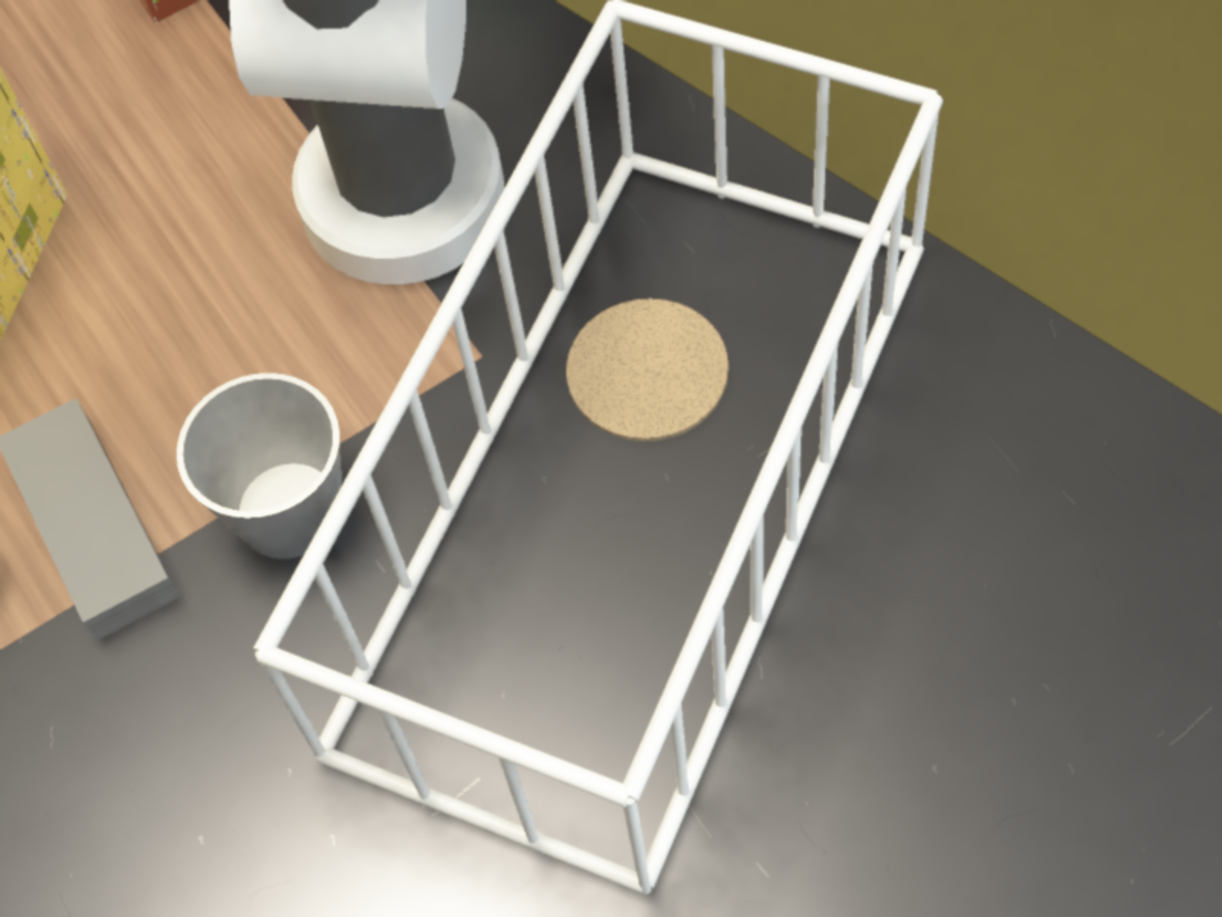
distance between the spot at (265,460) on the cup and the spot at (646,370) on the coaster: 21.8 centimeters.
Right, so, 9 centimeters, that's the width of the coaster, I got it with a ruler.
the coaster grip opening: 9 centimeters.
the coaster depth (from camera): 108.7 centimeters.
